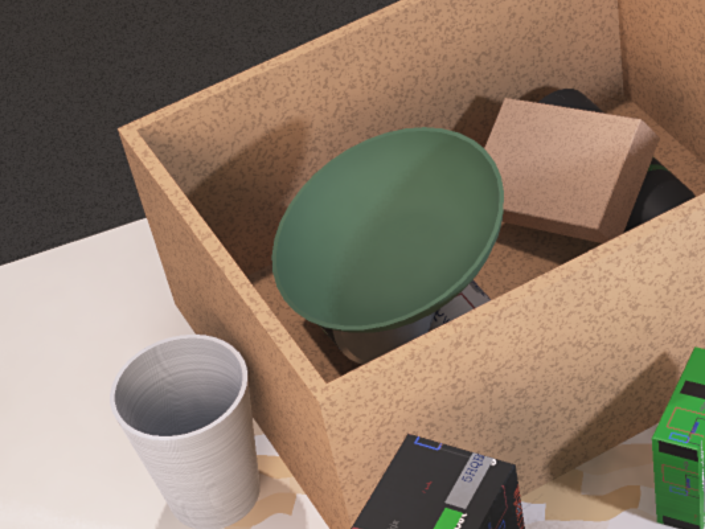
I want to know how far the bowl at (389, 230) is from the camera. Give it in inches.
~45.4 inches
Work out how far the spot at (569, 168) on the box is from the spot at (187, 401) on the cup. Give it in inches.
~12.2 inches
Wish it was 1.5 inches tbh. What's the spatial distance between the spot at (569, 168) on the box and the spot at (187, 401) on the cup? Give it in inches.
~12.2 inches
